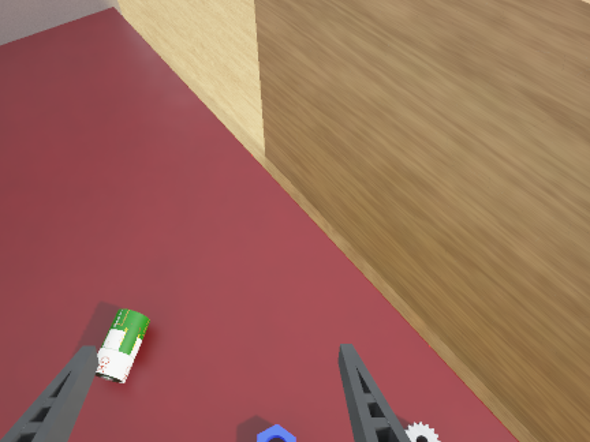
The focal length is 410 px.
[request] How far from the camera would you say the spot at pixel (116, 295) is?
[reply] Somewhere near 429 millimetres.
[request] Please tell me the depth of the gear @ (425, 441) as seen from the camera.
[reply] That's 345 millimetres.
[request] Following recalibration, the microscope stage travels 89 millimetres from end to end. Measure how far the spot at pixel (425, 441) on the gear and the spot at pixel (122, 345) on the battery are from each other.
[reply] roughly 276 millimetres
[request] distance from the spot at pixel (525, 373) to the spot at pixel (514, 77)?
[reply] Just about 610 millimetres.
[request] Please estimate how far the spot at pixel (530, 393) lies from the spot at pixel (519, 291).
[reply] Close to 278 millimetres.
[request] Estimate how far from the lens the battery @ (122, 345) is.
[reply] Roughly 368 millimetres.
